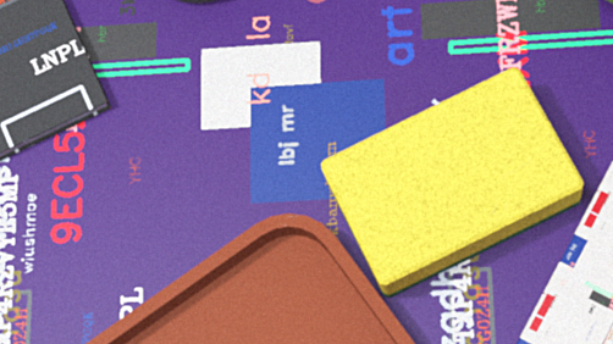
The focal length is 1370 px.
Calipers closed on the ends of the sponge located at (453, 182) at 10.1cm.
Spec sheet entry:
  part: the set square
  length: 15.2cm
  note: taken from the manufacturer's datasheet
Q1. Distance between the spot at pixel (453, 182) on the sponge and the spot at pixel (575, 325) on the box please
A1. around 8.4cm

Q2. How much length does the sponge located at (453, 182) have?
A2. 10.1cm

